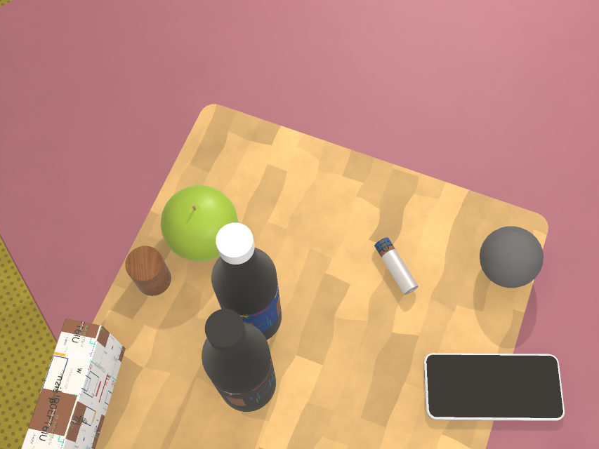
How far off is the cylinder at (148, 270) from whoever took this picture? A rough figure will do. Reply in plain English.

The depth is 77 cm.

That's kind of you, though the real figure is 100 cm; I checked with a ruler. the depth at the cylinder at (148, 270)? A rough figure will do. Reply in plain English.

Using the given value, 100 cm.

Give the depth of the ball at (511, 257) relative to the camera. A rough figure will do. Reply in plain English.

The depth is 99 cm.

